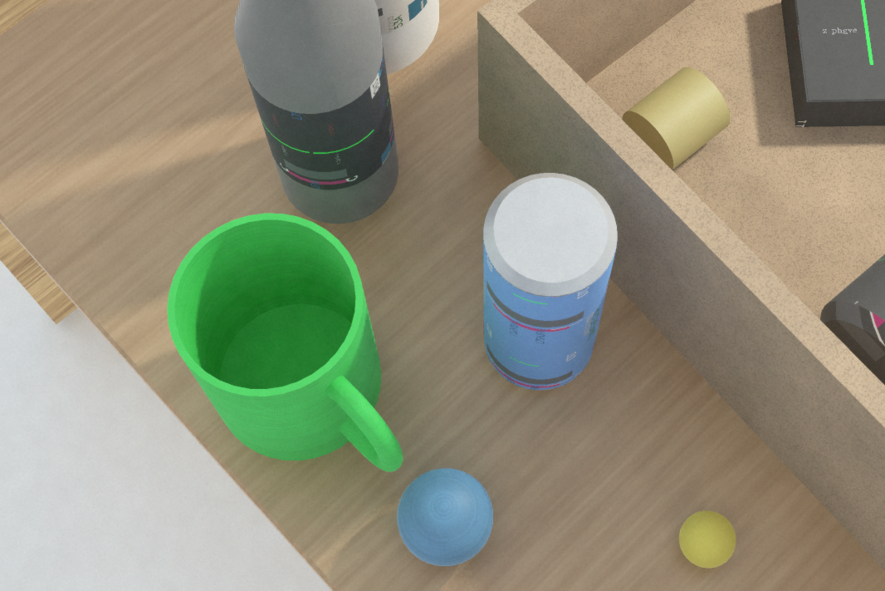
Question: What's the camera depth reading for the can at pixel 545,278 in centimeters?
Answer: 52.9

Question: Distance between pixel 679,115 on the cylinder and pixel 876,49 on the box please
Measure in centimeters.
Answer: 11.1

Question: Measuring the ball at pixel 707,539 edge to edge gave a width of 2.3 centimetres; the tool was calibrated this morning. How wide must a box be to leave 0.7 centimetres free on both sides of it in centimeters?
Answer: 3.7

